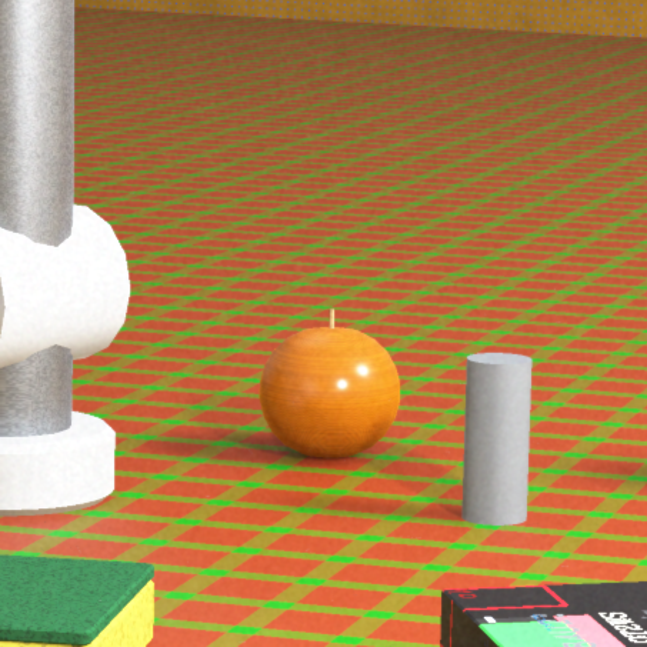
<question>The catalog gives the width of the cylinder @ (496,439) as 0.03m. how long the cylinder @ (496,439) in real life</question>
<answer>0.08m</answer>
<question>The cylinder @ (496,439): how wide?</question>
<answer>0.03m</answer>
